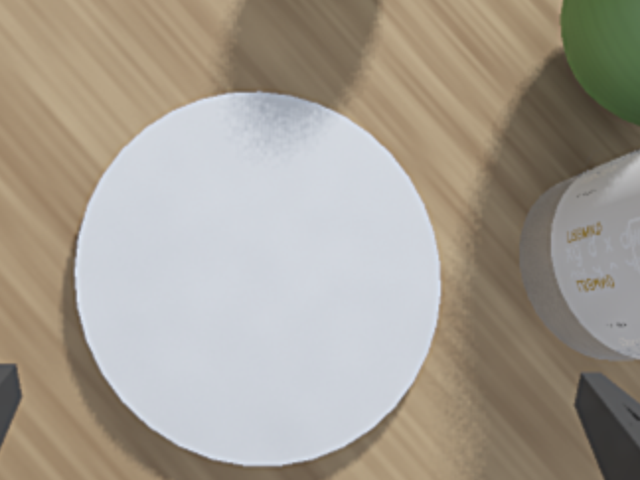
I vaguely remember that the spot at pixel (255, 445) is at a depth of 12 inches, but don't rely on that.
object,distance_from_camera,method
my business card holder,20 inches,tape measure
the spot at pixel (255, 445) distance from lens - 6.5 inches.
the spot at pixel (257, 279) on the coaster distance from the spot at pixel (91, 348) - 1.7 inches.
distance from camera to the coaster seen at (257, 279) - 6.8 inches.
